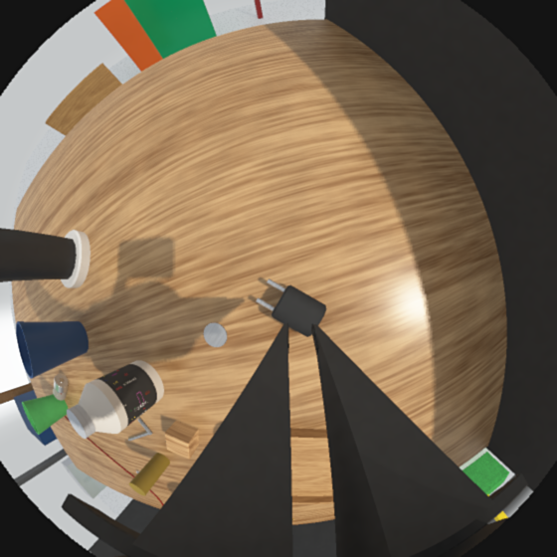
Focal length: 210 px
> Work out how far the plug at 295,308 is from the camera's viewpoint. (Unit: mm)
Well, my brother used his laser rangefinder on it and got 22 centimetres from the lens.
220
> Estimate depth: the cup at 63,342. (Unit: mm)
216
